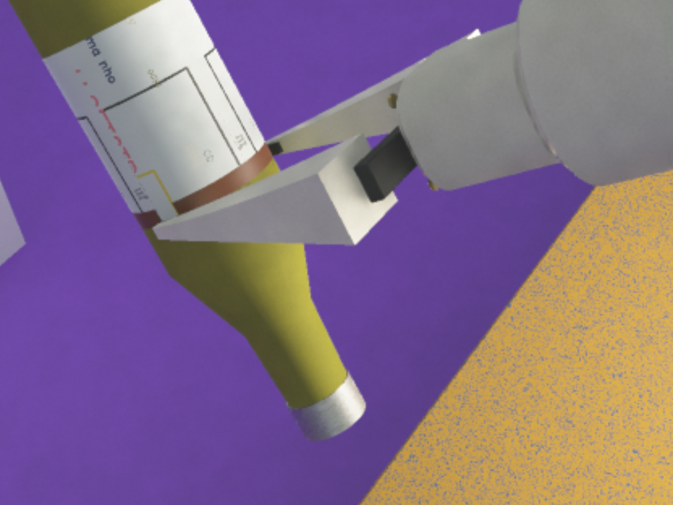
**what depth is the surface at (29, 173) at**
The surface at (29, 173) sits about 70.6 inches away.

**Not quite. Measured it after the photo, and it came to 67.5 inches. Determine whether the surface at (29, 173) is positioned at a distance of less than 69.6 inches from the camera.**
Yes.

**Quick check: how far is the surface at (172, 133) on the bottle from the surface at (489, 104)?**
It comes to 5.1 inches.

